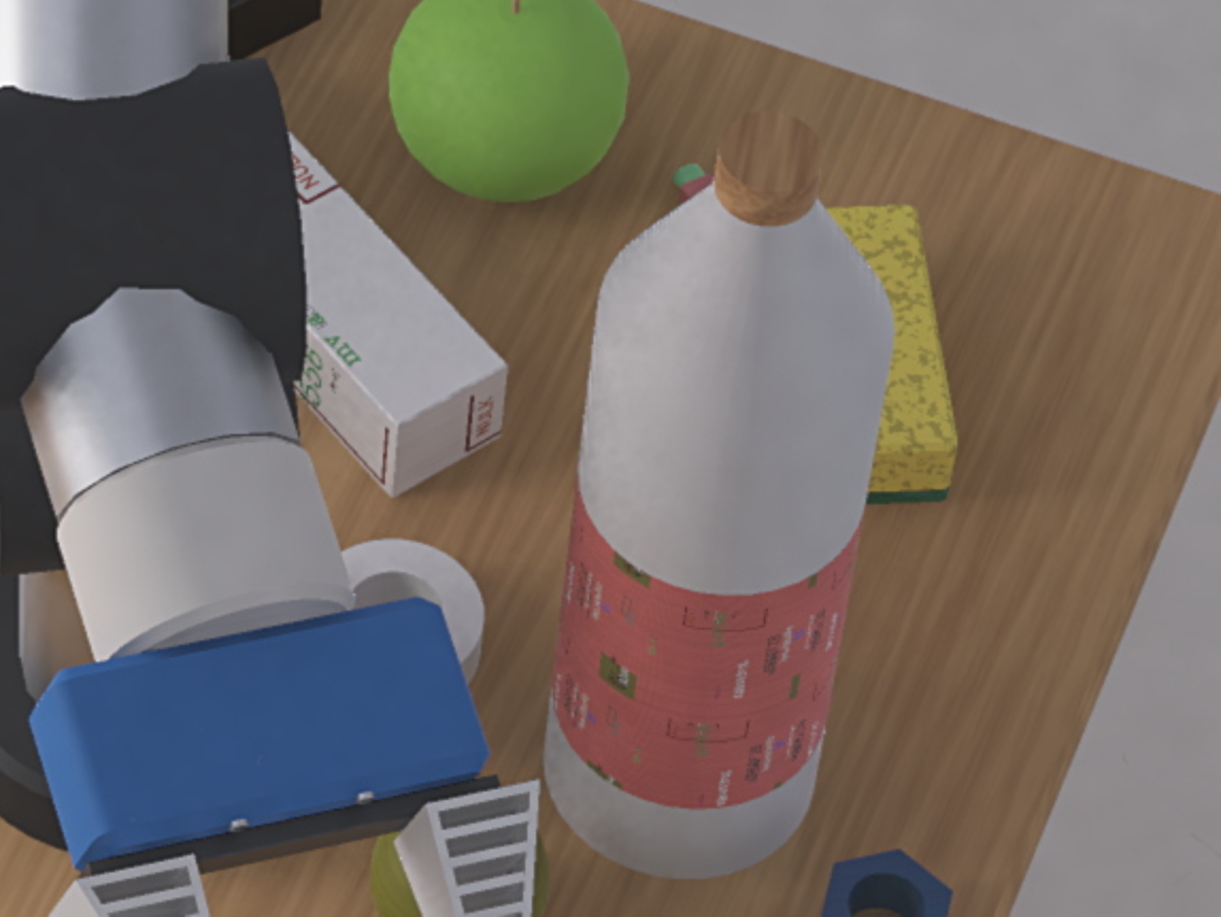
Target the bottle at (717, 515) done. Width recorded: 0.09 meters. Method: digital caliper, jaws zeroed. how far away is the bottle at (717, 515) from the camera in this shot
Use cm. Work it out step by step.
Real size ≈ 9.0 cm, as given
Opposite edges: (576, 476), (861, 511)
Size in pixels = √((861 - 576)² + (511 - 476)²) = 287 px
Focal length ≈ 6340 px
Distance from the camera = focal length · real size / size in pixels = 6340 · 9.0 / 287 = 198.8 cm
